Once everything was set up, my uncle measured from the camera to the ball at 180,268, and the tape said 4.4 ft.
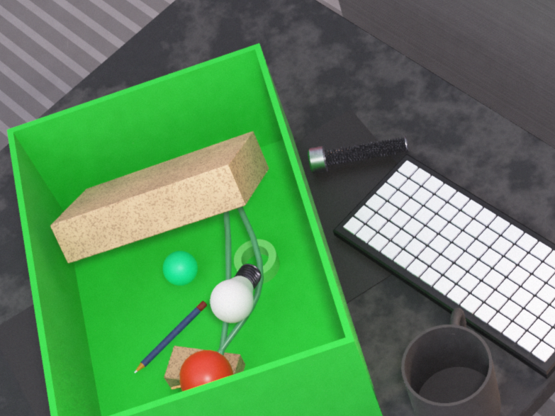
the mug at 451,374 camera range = 4.1 ft.
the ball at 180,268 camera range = 4.4 ft.
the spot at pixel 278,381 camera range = 3.7 ft.
